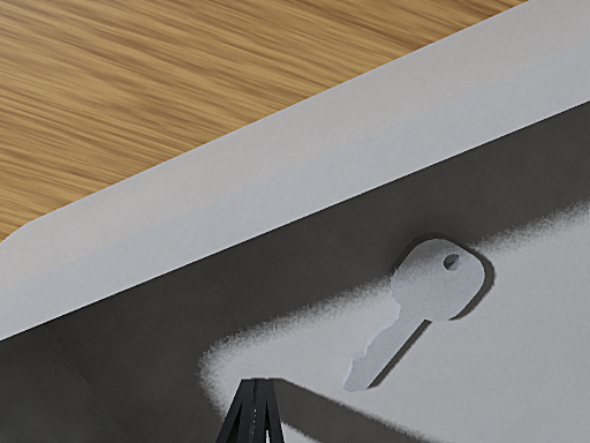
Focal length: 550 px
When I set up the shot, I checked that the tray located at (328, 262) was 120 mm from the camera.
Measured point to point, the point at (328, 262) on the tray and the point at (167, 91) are 49 mm apart.
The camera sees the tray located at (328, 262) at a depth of 120 mm.
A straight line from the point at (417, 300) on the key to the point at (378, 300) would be 9 mm long.
